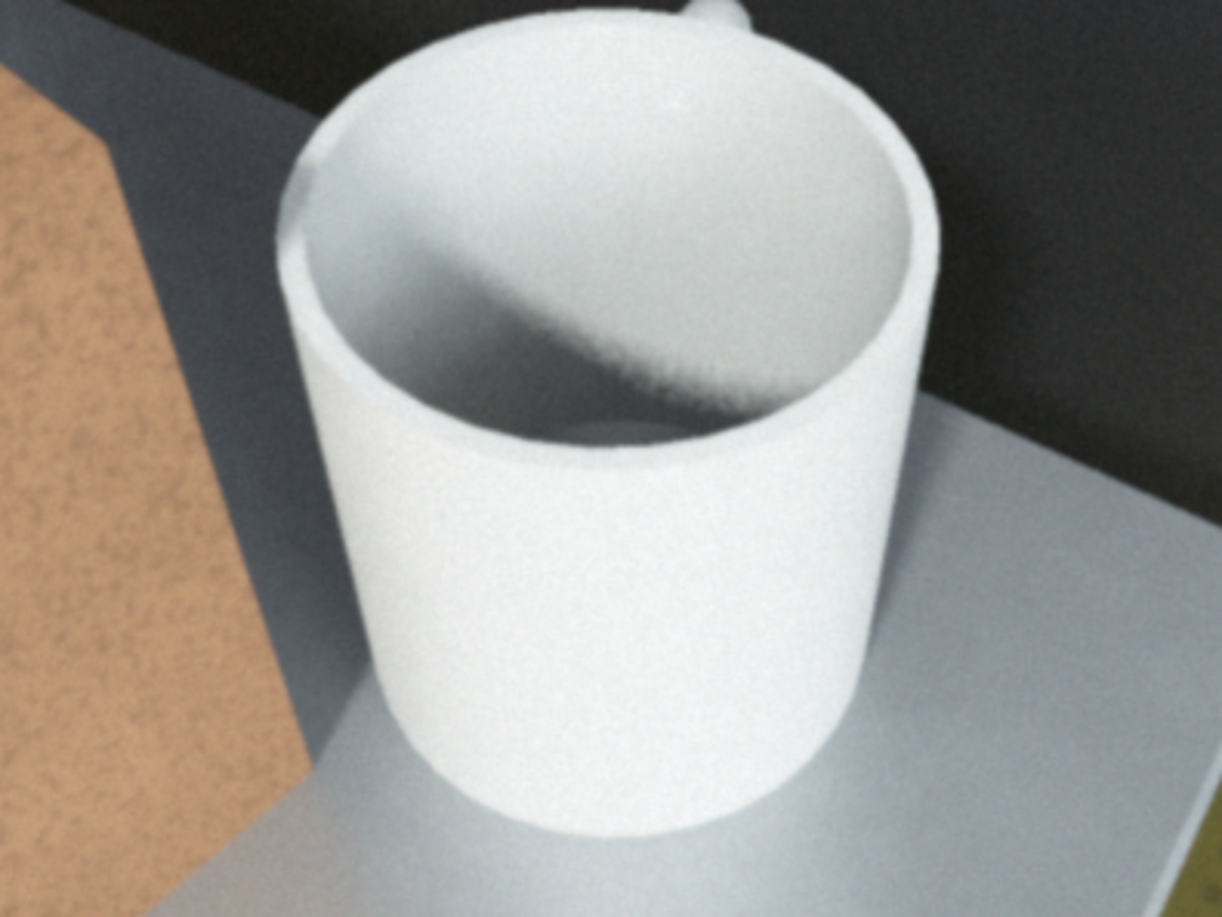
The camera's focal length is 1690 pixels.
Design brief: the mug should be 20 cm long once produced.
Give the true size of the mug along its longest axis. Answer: 11.4 cm.
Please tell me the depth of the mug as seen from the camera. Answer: 26.6 cm.
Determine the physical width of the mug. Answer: 7.3 cm.
